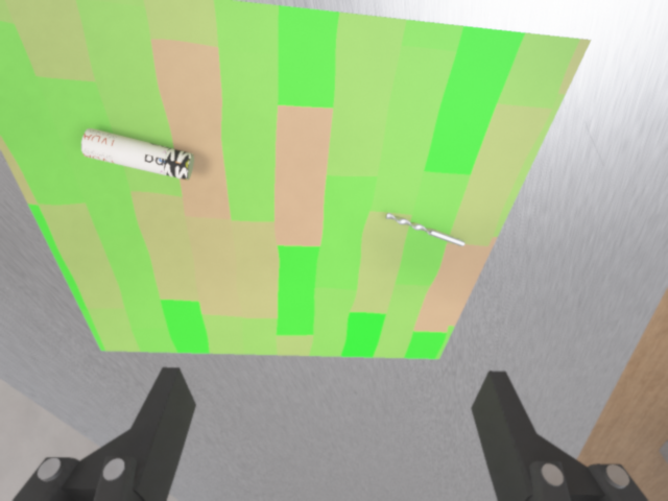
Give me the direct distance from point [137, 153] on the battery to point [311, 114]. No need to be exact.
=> 9 cm
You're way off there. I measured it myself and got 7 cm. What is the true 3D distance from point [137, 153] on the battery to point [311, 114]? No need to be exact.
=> 7 cm
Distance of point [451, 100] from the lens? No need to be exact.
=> 15 cm
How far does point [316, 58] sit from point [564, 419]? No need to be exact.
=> 36 cm
